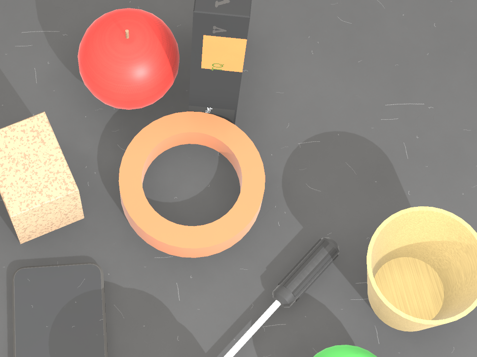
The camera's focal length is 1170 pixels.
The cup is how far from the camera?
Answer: 876 millimeters
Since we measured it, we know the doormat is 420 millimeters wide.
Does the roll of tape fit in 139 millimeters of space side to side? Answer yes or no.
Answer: Yes
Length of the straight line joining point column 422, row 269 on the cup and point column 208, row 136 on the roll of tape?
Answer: 189 millimeters
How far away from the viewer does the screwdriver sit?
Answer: 858 millimeters
